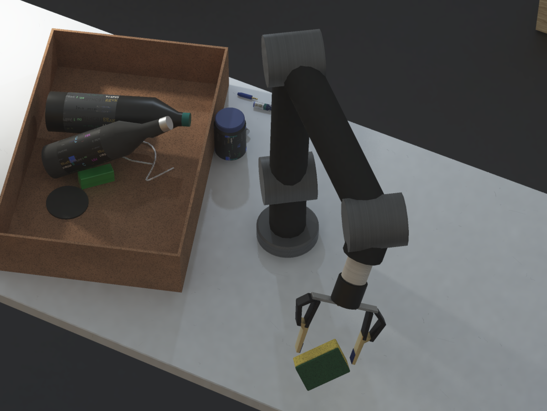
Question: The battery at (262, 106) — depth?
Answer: About 4.76 meters

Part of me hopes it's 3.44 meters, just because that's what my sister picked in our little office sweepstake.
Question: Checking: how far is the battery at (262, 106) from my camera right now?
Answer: About 4.76 meters

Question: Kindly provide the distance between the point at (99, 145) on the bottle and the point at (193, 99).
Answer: About 0.34 meters

